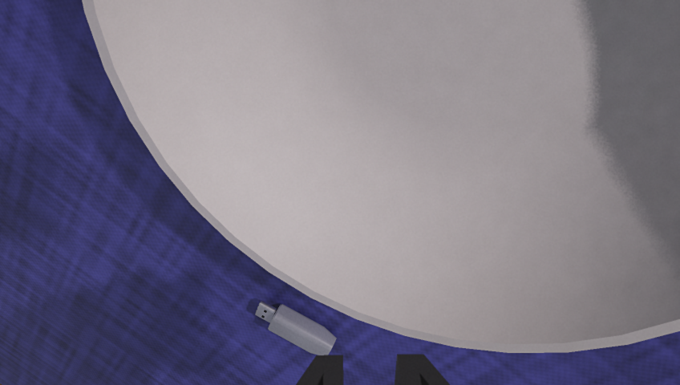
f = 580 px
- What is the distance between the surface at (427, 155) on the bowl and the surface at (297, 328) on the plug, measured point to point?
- I get 9.2cm.
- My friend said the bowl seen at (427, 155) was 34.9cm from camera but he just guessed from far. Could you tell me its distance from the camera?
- That's 15.1cm.
